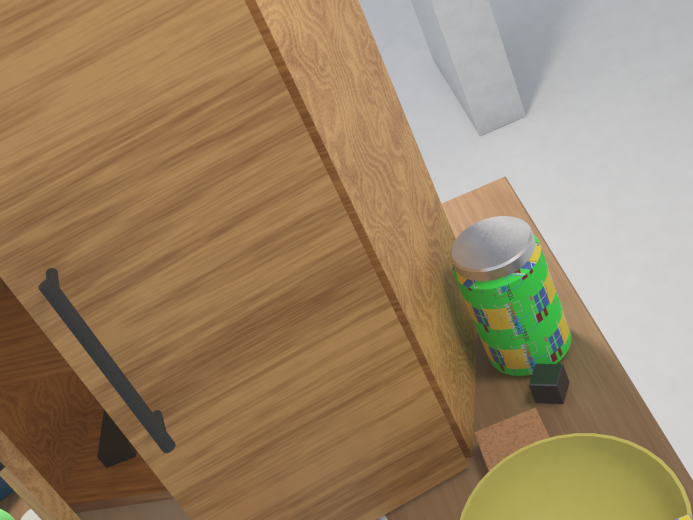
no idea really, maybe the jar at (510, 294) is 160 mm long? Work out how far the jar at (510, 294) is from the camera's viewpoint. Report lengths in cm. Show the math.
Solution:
Physical span: about 14.7 cm
Edge pixels: (480, 220), (540, 363)
Span in pixels = sqrt((540 - 480)^2 + (363 - 220)^2) = 155 px
Focal length: about 950 px
Depth = focal length * physical span / span in pixels = 950 * 14.7 / 155 = 90.1 cm
